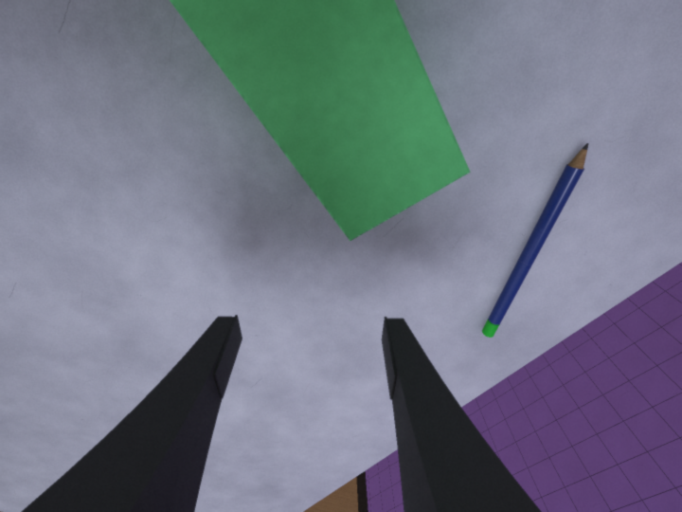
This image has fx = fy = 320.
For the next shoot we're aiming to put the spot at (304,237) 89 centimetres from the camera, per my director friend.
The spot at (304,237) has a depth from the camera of 18 centimetres.
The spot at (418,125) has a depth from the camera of 9 centimetres.
